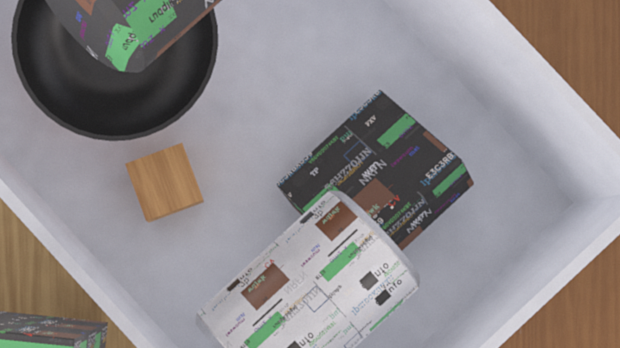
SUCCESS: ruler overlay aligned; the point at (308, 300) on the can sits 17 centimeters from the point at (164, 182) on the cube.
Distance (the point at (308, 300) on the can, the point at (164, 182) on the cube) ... 17 centimeters
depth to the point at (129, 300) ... 101 centimeters
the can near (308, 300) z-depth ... 91 centimeters
